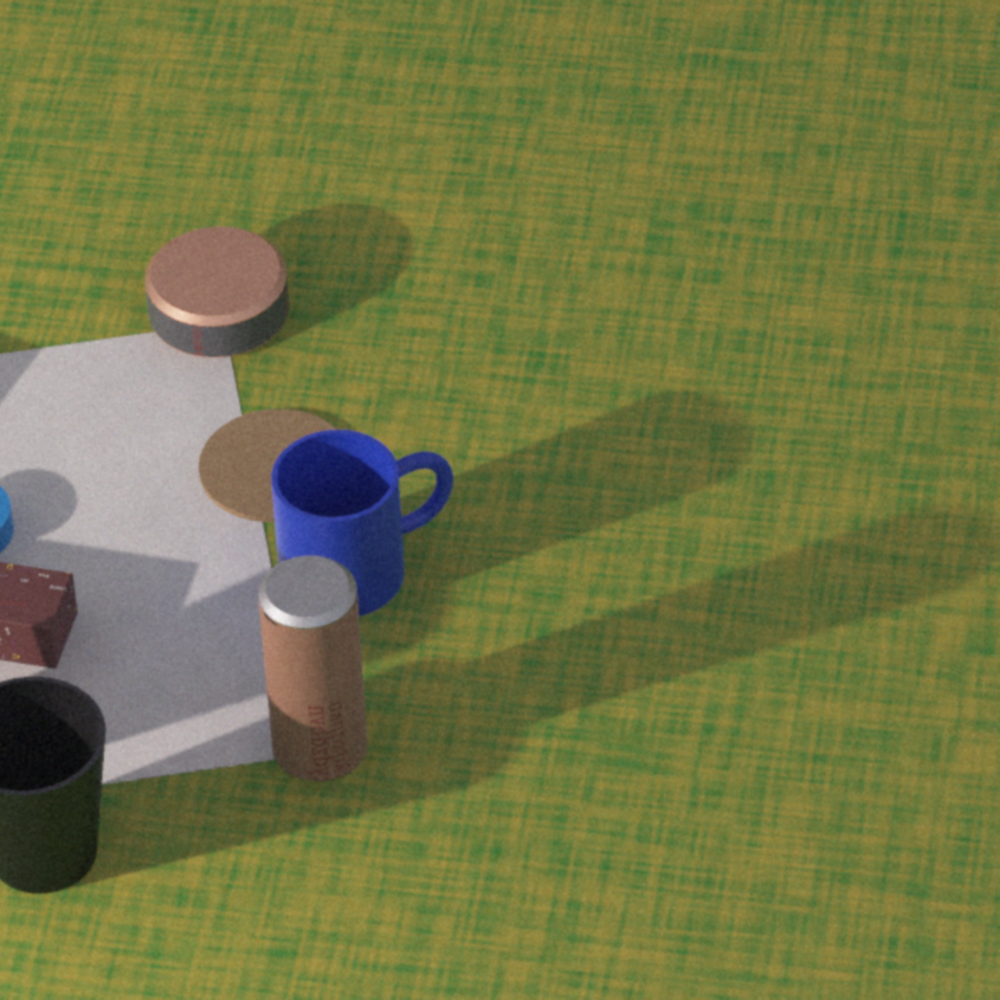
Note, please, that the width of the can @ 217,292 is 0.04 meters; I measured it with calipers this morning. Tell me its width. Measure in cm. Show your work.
True span = 4.0 cm (as stated)
So the width is 4.0 cm.
